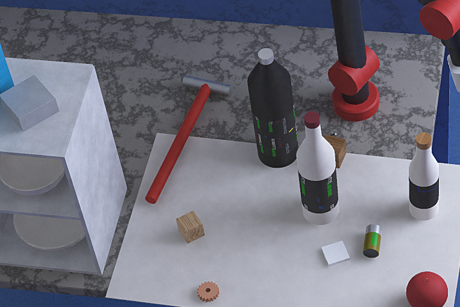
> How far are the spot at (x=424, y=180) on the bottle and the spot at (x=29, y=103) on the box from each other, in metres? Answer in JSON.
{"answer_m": 0.78}
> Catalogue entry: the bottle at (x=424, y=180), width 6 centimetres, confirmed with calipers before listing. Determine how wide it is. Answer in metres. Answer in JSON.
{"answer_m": 0.06}
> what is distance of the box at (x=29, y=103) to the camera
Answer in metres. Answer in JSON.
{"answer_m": 2.83}
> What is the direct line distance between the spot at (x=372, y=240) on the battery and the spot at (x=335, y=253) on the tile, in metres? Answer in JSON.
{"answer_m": 0.08}
